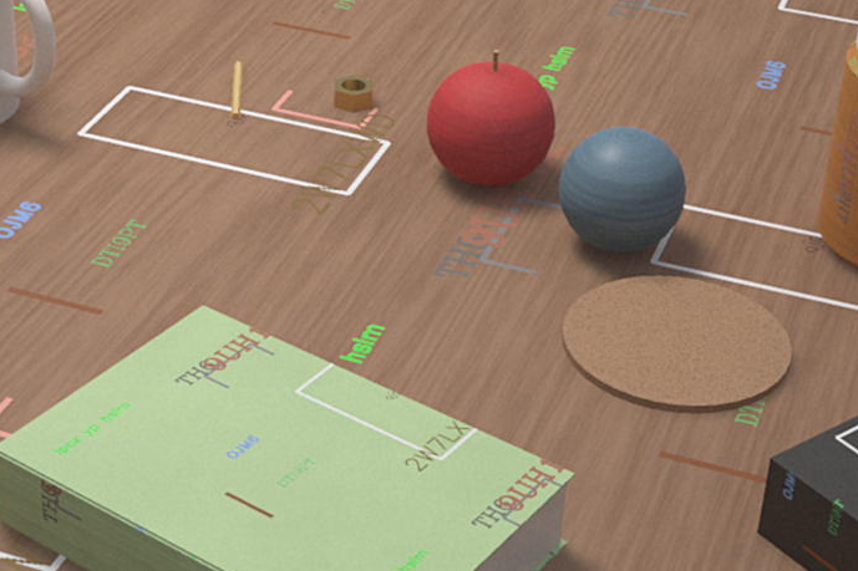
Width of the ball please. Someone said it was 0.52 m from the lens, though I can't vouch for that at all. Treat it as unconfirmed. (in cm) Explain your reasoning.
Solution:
Depth ≈ 89.2 cm
Opposite edges: (559, 189), (685, 189)
Apparent size = 685 − 559 = 126 px
Focal length ≈ 2020 px
Real size = depth × apparent size / focal length = 89.2 × 126 / 2020 = 5.6 cm
